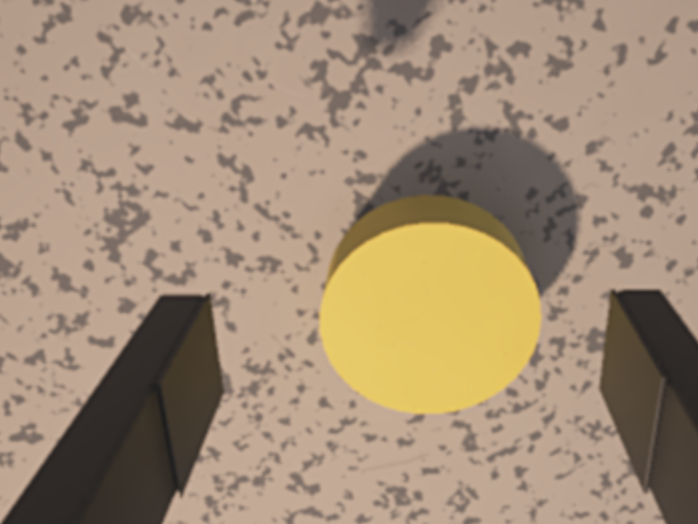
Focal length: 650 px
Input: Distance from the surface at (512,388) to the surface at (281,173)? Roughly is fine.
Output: Approximately 9 centimetres.
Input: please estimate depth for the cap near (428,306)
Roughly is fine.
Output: Around 16 centimetres.
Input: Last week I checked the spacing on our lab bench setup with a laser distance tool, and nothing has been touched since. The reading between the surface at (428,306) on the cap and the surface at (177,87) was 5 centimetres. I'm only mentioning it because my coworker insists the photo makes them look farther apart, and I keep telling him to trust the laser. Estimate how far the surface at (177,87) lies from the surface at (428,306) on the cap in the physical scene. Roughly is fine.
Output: 5 centimetres
